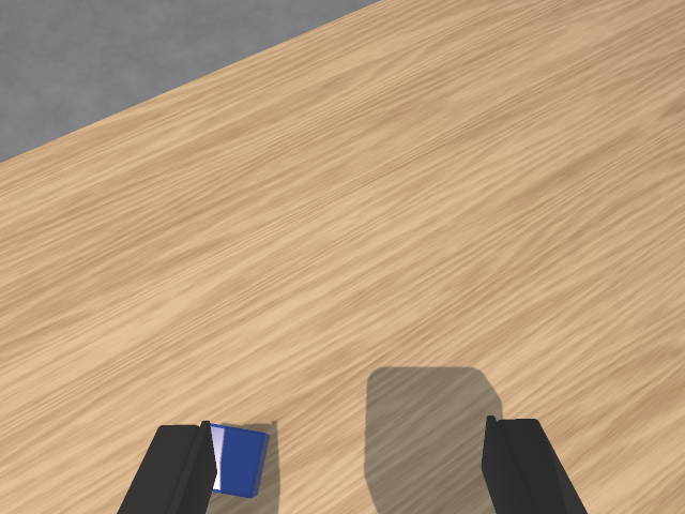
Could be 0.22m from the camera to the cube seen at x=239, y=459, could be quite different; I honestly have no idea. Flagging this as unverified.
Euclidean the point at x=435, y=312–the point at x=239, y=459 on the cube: 0.092m.
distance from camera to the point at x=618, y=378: 0.193m.
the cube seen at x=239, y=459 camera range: 0.157m.
